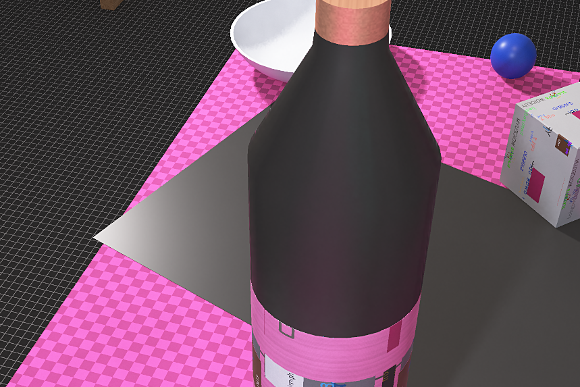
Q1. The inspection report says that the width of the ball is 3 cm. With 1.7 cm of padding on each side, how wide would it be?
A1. 6.4 cm

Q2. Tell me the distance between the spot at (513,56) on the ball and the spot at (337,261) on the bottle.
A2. about 39.2 cm

